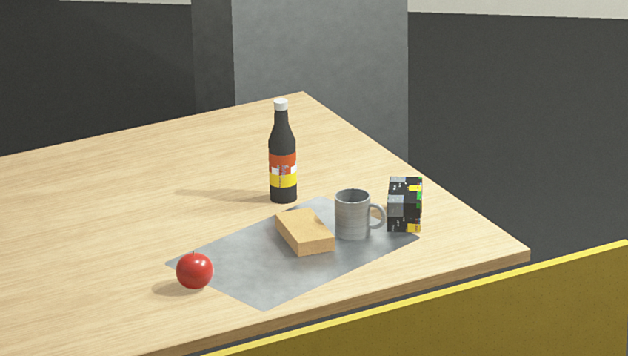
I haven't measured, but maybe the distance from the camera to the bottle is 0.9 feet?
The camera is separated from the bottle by 13.9 feet.
